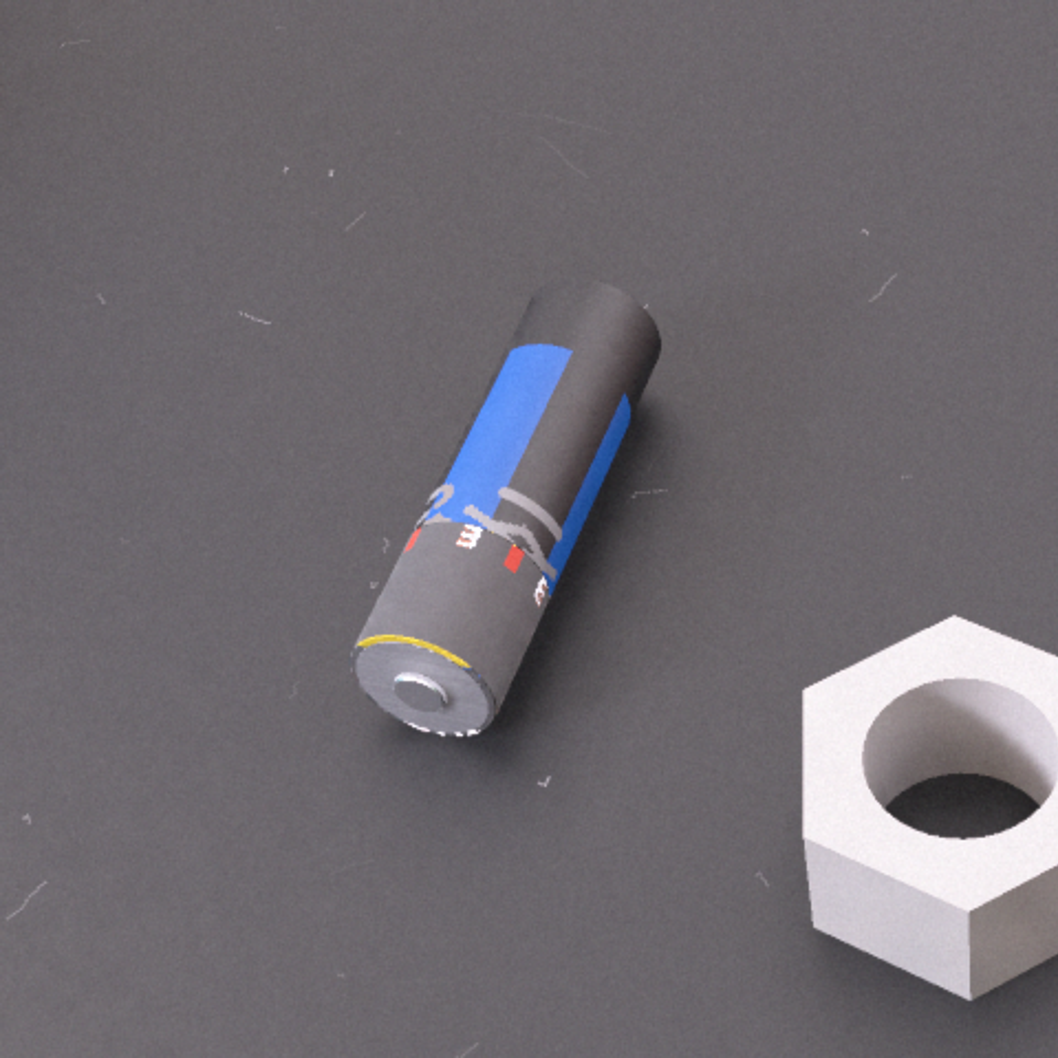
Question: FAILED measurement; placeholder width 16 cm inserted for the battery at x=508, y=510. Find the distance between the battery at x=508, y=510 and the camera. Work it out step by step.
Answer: Physical size ~ 2.0 cm
Edges: (444, 472), (576, 538)
Size in the image = sqrt((576 - 444)**2 + (538 - 472)**2) = 148 px
Focal length ~ 2530 px
Distance = focal length * physical size / size in the image = 2530 * 2.0 / 148 = 34.2 cm
